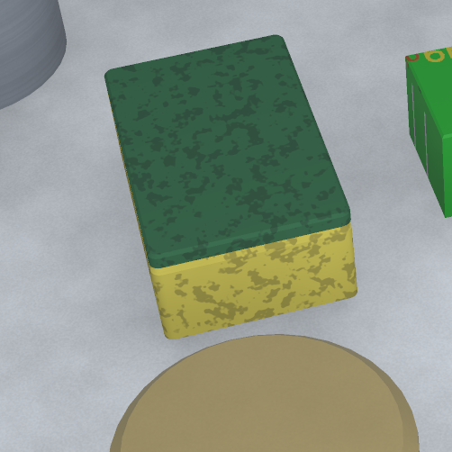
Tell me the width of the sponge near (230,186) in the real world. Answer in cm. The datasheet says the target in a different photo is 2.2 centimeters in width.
~6.4 centimeters

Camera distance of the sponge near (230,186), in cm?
~50.1 centimeters

